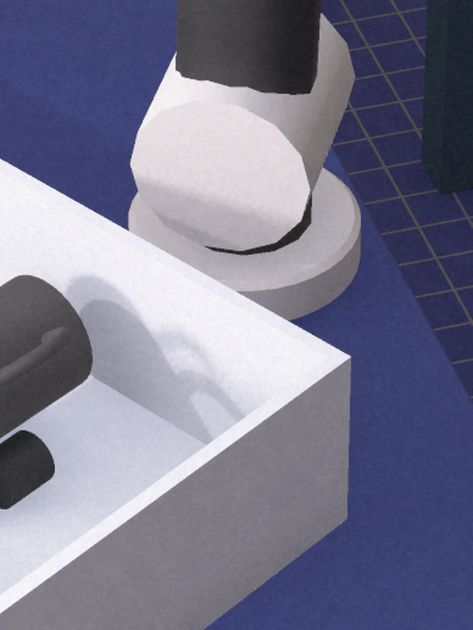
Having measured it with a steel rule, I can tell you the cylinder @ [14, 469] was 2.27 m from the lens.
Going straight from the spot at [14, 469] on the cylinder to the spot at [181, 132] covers 0.27 m.
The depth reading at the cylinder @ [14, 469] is 2.27 m.
